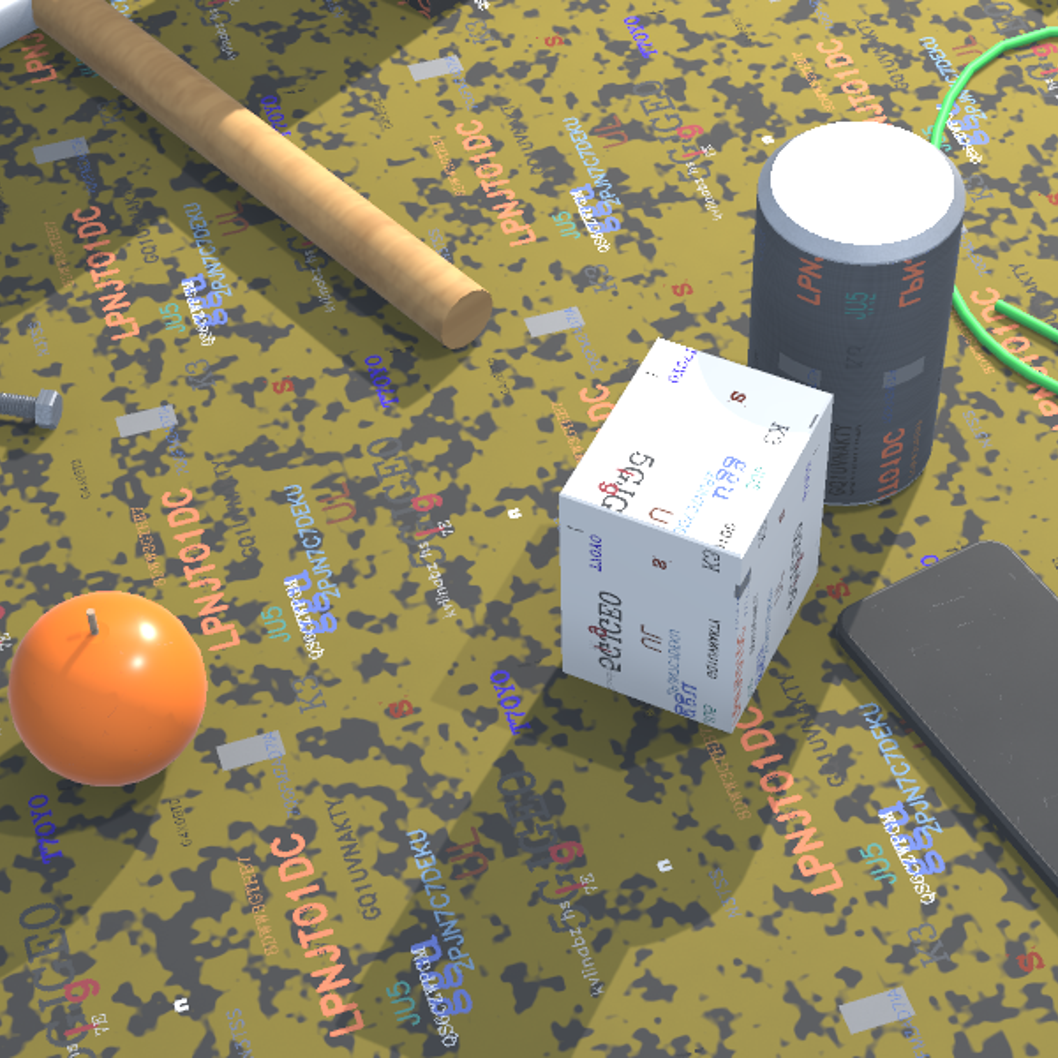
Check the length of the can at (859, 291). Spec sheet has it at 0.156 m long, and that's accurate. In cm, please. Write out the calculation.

True span = 15.6 cm (from the question)
There's nothing to calculate: the length is 15.6 cm.
